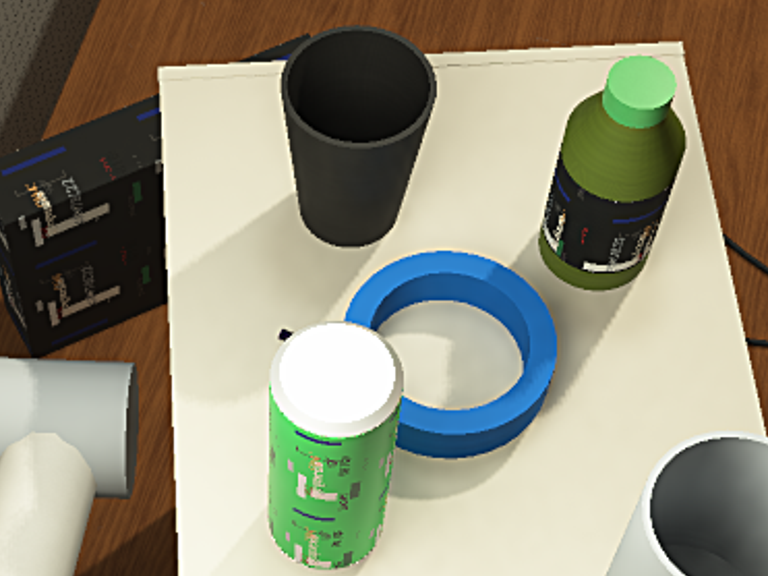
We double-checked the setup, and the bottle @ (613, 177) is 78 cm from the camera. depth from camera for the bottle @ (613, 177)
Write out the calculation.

Depth = 78.0 cm (from the question)
So the depth is 78.0 cm.
